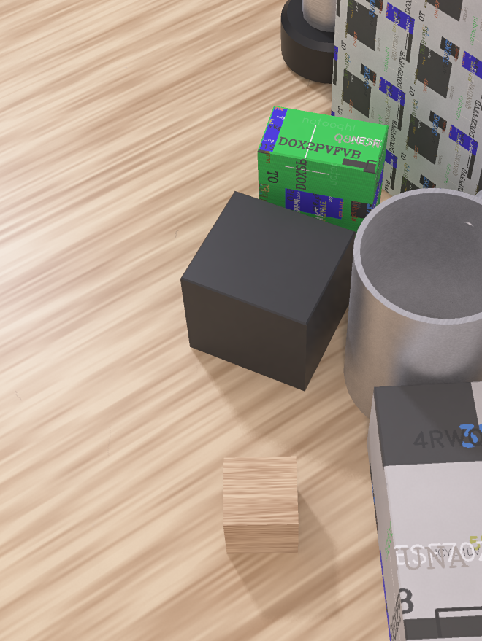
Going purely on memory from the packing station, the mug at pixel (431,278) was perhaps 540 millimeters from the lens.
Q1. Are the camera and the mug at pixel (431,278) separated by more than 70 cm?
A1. no

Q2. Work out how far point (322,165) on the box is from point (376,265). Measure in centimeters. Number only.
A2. 5.9

